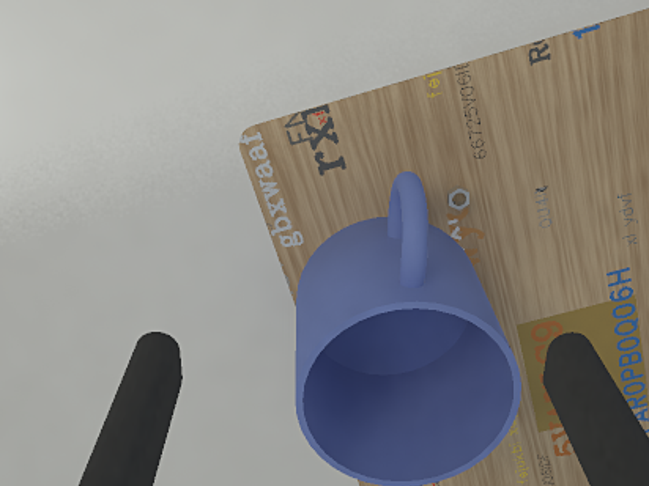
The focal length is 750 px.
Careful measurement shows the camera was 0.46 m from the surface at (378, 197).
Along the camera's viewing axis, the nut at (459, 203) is 0.46 m out.
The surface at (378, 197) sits 0.46 m from the camera.
